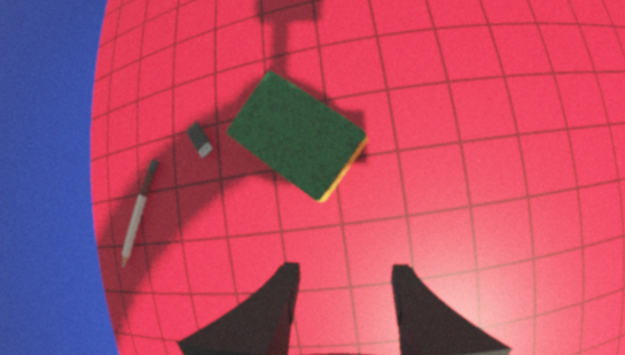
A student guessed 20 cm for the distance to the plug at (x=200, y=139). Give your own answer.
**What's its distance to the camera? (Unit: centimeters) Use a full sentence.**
The camera sees the plug at (x=200, y=139) at a depth of 30.1 cm.

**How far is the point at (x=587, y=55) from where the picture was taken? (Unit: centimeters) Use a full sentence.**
The distance between the lens and the point at (x=587, y=55) is 22.5 cm.

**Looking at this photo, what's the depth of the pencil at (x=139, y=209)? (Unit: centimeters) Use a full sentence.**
The camera sees the pencil at (x=139, y=209) at a depth of 31.8 cm.

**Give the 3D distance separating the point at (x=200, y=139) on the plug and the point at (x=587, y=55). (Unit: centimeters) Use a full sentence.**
The 3D distance between the point at (x=200, y=139) on the plug and the point at (x=587, y=55) comes to 40.1 cm.

